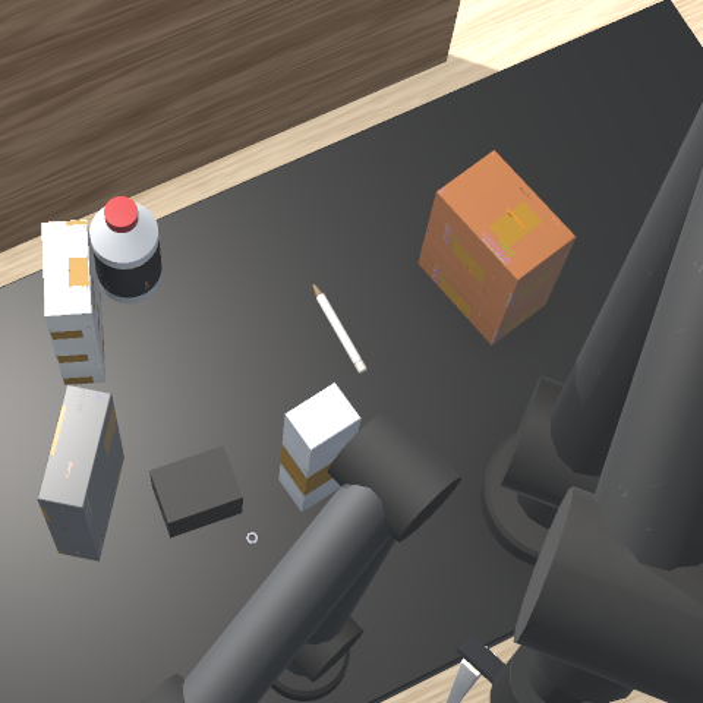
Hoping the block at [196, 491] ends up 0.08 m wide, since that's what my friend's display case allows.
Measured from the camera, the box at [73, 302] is 1.38 m away.
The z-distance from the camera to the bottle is 1.47 m.
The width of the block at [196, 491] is 0.07 m.
